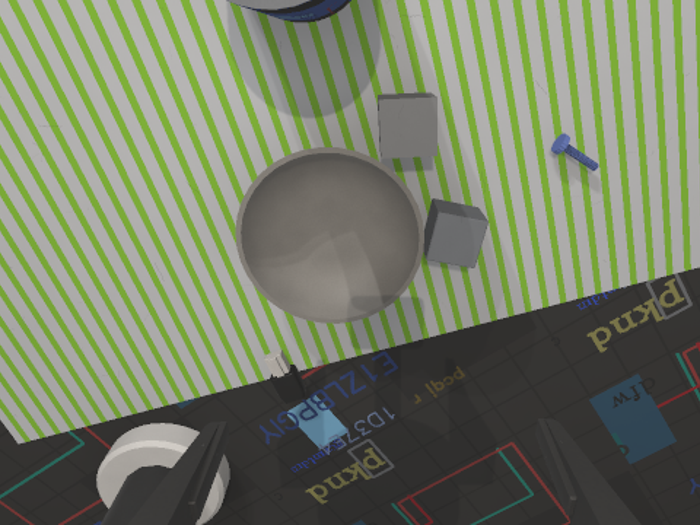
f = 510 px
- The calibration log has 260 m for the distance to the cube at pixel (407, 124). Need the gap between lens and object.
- That 260 m doesn't fit this picture. I'd estimate 260 mm.
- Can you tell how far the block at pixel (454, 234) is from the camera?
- Its depth is about 283 mm.
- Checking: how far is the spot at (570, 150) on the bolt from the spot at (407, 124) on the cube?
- I get 101 mm.
